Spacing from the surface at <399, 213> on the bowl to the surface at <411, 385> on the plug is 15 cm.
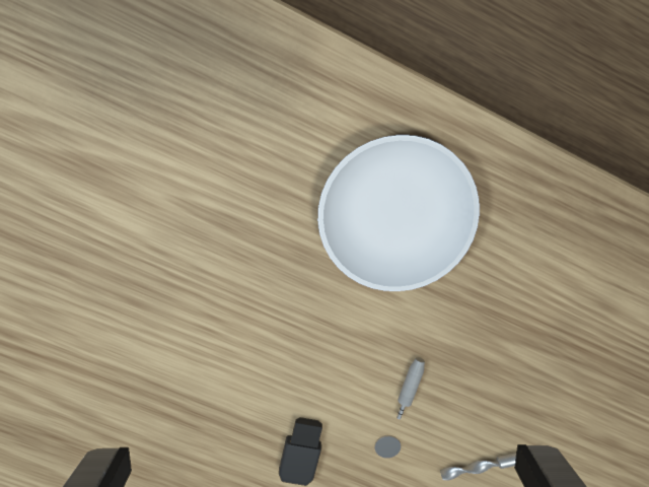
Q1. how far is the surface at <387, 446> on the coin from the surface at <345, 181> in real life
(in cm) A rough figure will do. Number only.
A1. 25

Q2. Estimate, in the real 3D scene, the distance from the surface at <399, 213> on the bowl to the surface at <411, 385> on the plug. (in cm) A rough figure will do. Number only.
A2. 15

